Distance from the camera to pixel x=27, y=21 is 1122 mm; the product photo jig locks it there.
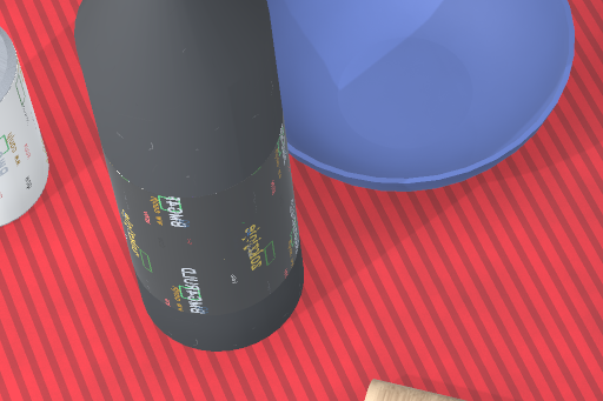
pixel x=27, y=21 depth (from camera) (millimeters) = 1122
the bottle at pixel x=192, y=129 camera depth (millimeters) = 862
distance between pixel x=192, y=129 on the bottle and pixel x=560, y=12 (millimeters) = 257
